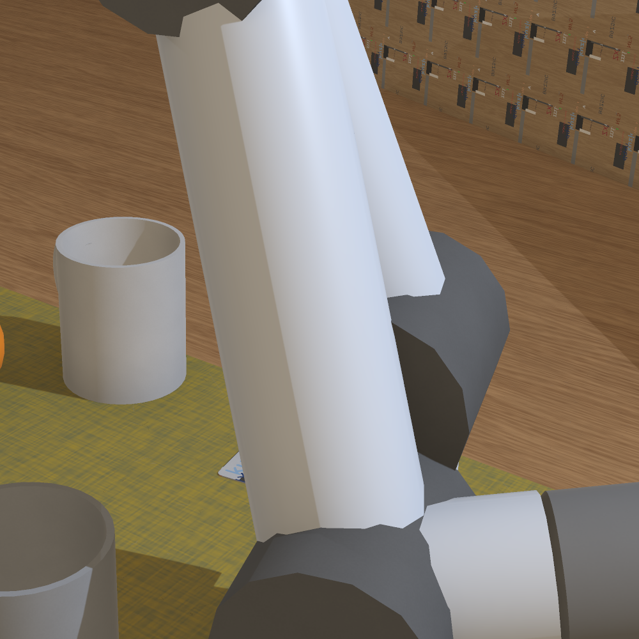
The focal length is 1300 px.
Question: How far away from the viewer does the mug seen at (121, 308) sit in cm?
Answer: 77.3 cm

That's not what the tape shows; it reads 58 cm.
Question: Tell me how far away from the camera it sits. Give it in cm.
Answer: 58 cm

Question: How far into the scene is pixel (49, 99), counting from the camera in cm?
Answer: 285.7 cm

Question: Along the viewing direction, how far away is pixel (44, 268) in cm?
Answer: 206.9 cm

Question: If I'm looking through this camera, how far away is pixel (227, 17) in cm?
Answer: 33.3 cm

